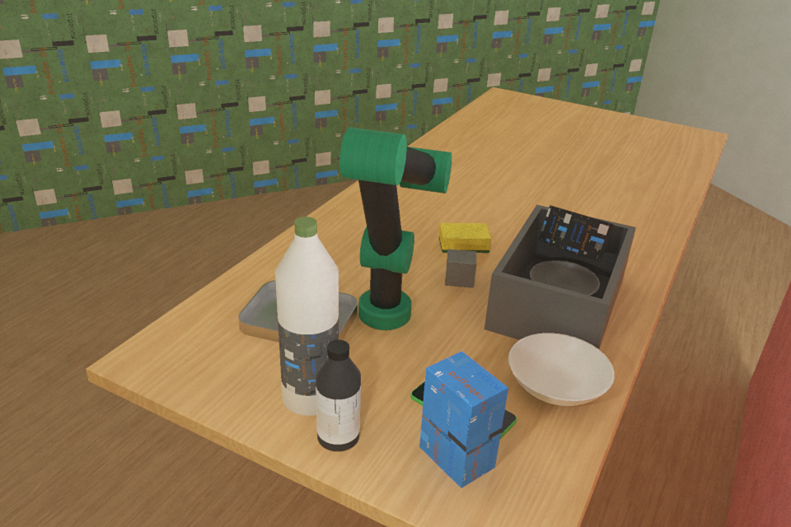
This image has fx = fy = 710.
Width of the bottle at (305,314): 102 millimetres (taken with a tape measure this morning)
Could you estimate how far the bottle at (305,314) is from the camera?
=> roughly 1177 millimetres
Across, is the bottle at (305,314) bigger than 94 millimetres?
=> yes
